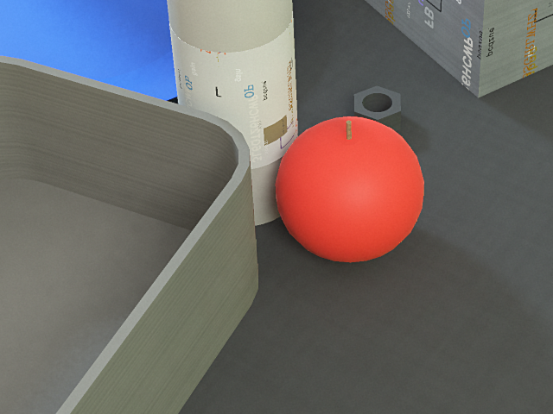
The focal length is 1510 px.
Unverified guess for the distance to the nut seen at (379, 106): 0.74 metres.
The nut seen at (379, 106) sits 0.85 metres from the camera.
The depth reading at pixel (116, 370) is 0.62 metres.
